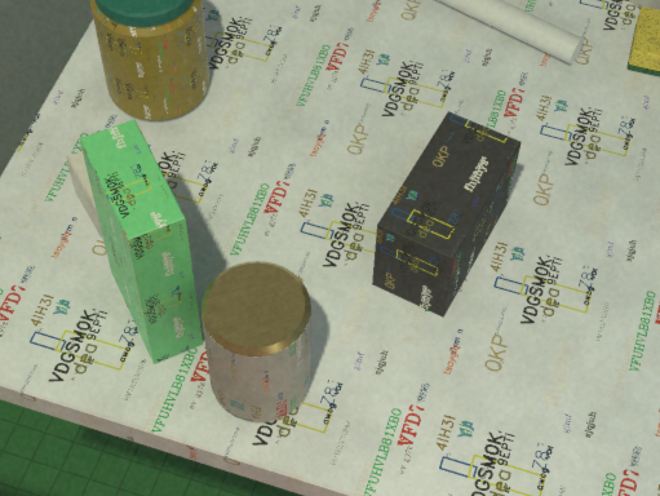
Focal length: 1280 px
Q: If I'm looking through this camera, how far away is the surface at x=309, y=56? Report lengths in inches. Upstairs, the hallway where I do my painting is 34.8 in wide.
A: Close to 44.3 in.
